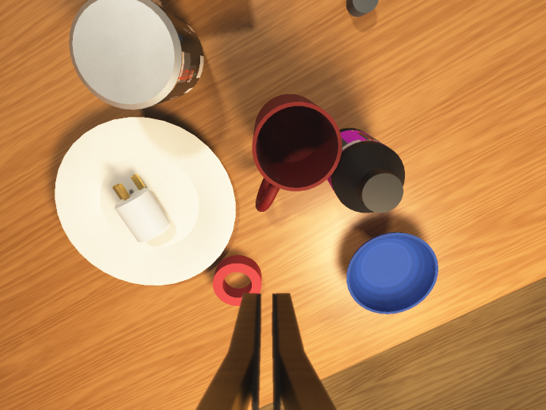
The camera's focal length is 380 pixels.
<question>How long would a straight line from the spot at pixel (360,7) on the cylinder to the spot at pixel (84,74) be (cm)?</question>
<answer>22.5</answer>
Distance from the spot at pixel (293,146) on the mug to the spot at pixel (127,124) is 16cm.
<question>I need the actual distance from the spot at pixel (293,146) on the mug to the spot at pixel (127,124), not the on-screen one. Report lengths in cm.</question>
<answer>16</answer>
